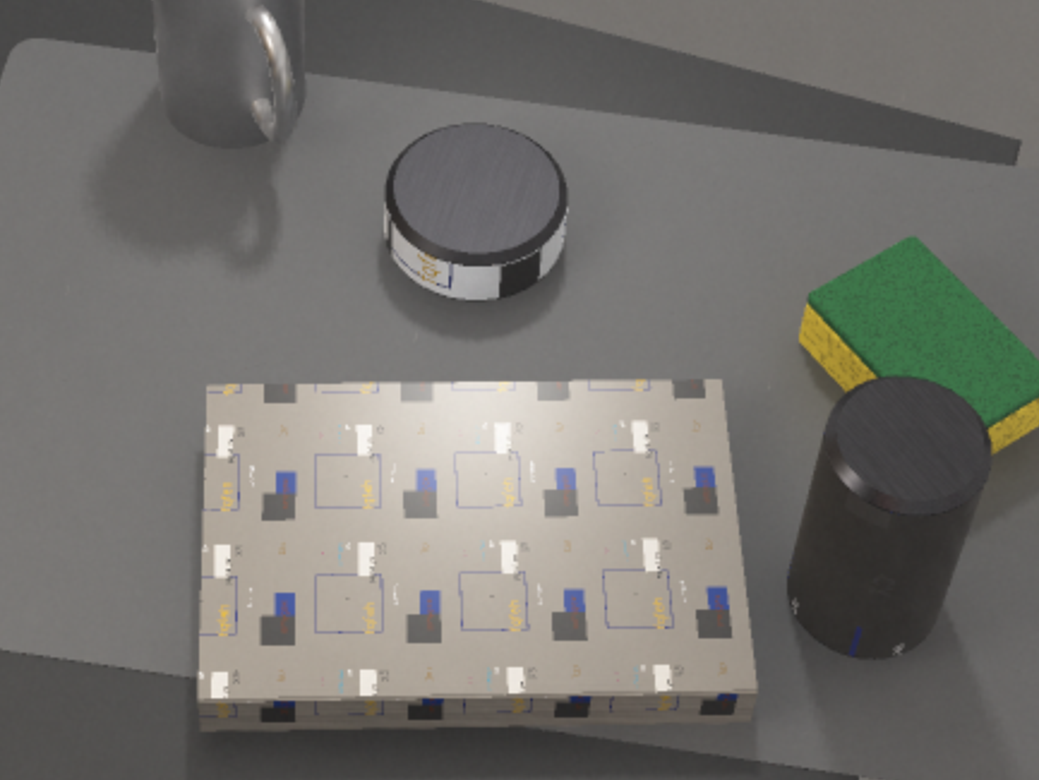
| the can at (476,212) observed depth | 118.9 cm |
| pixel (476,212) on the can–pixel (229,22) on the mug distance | 14.2 cm |
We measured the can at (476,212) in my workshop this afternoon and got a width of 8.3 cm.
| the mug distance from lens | 118.6 cm |
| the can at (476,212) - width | 8.3 cm |
